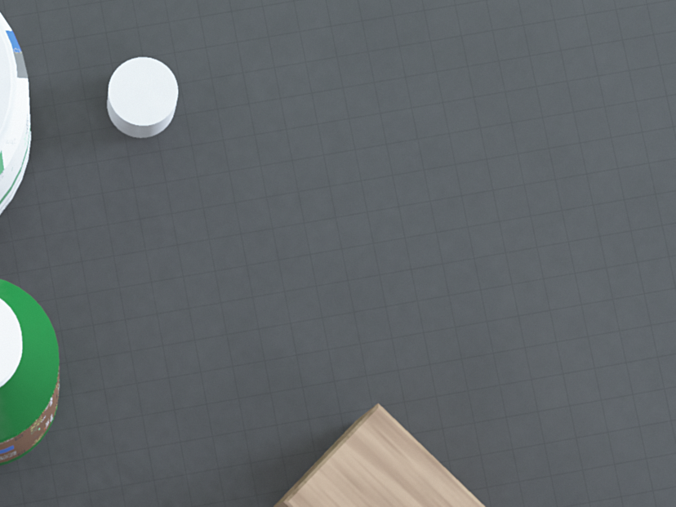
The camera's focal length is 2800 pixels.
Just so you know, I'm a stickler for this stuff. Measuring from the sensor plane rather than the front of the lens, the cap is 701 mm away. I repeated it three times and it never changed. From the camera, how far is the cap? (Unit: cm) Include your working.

Distance = 70.1 cm (your figure)
No estimate is needed, so the answer is 70.1 cm.
